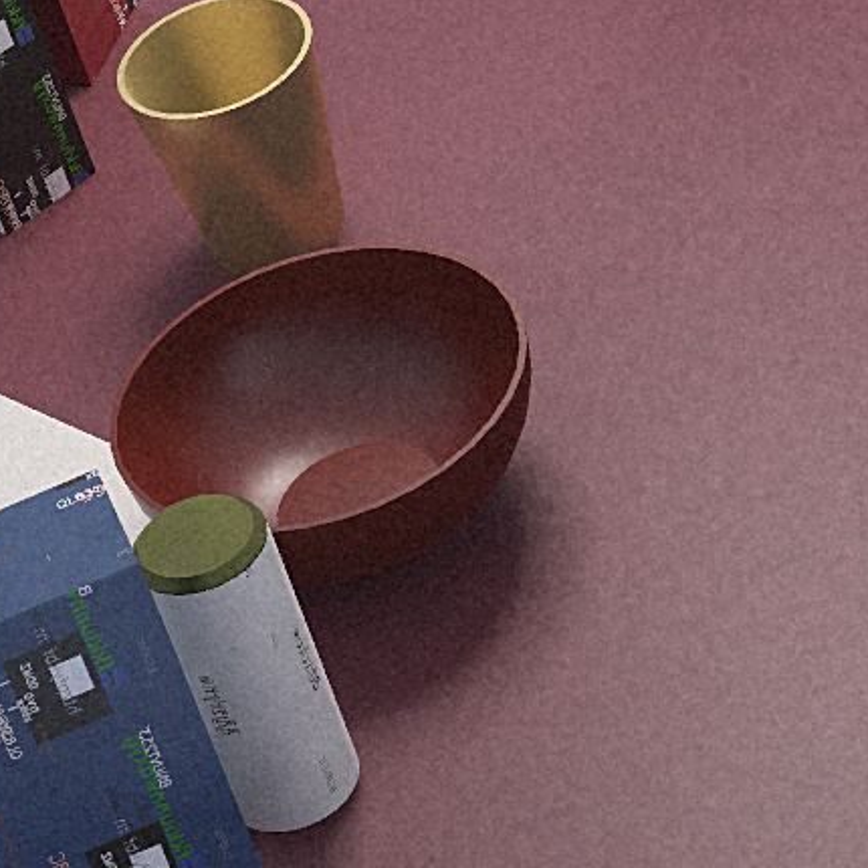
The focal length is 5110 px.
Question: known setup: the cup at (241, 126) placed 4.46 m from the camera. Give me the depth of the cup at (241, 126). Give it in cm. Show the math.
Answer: Depth = 446.0 cm, as given
So the depth is 446.0 cm.
